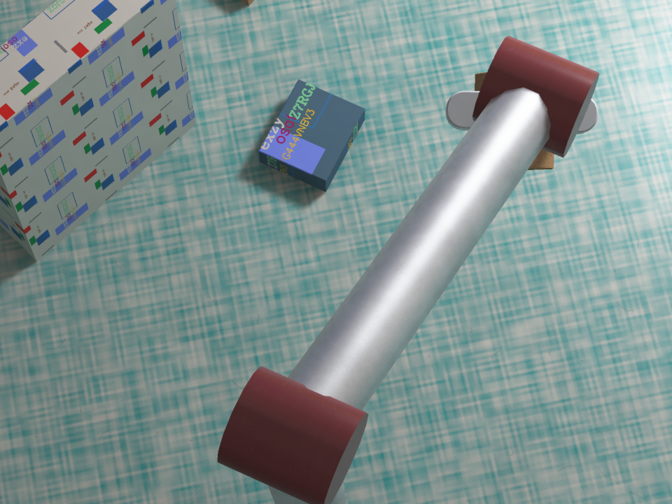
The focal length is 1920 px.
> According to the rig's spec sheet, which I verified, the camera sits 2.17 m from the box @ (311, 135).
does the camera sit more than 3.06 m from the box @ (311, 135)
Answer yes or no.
No
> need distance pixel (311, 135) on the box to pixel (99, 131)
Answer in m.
0.27 m
